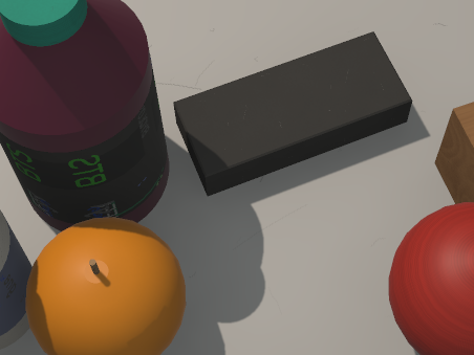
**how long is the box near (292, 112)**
10.3 cm

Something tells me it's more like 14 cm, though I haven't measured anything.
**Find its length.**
10.3 cm

